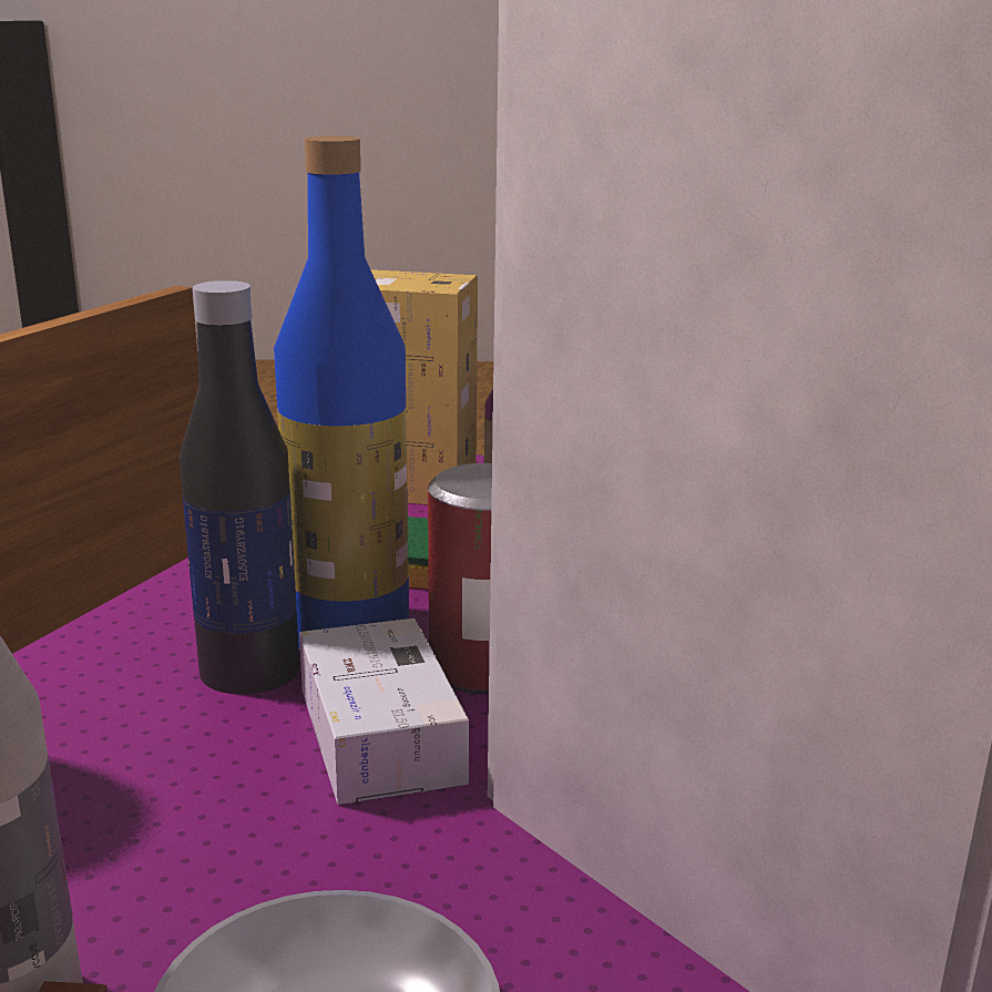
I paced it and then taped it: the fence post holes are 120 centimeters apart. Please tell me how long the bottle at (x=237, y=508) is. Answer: Approx. 23.5 centimeters.
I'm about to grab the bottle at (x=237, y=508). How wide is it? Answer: Approx. 5.8 centimeters.
